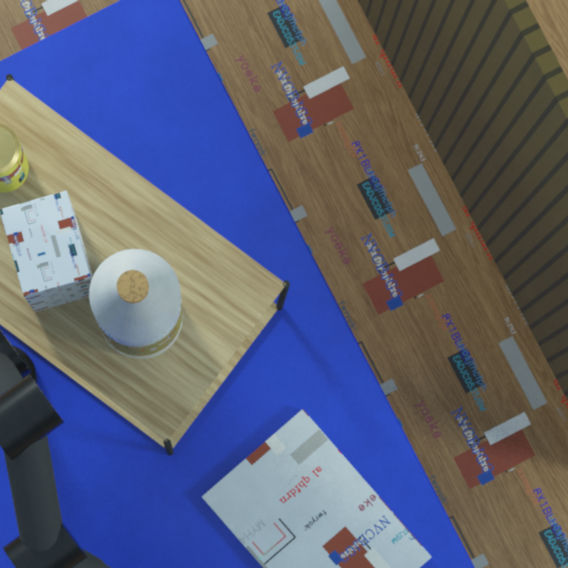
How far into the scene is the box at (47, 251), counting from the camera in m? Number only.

2.51

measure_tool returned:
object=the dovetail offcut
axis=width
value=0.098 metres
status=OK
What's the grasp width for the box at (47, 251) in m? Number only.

0.07

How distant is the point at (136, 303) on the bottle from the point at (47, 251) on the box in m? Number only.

0.18

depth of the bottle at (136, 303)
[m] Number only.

2.37

